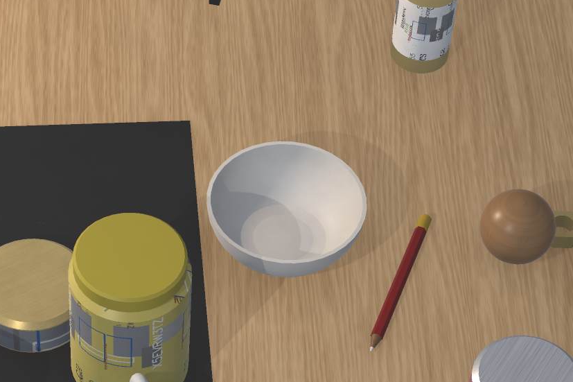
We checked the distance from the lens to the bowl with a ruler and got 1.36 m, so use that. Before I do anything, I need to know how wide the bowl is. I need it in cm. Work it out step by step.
Depth = 136.0 cm (from the question)
Edge pixels: (207, 209), (366, 209)
Span in the image = 366 - 207 = 159 px
Focal length ≈ 2110 px
Physical span = depth × span in the image / focal length = 136.0 × 159 / 2110 = 10.2 cm
